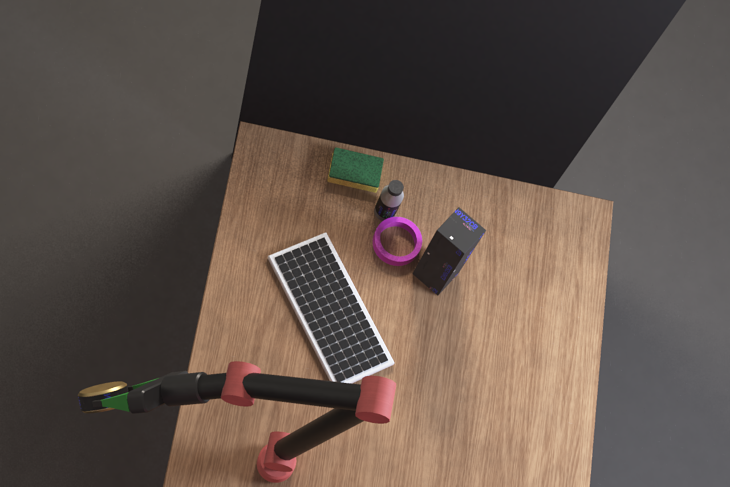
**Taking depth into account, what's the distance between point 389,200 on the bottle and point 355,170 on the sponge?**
0.13 meters

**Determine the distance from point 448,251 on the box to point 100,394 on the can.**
0.71 meters

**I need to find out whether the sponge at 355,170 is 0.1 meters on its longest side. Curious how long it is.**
0.11 meters

